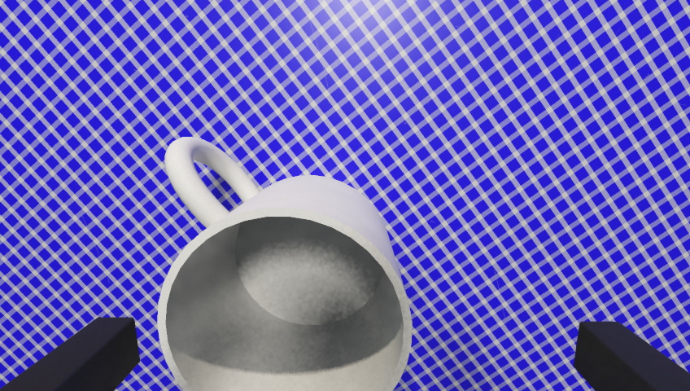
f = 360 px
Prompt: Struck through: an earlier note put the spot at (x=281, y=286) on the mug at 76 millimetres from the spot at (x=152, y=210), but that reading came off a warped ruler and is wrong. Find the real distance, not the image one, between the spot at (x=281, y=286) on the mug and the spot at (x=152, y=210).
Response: 84 millimetres.

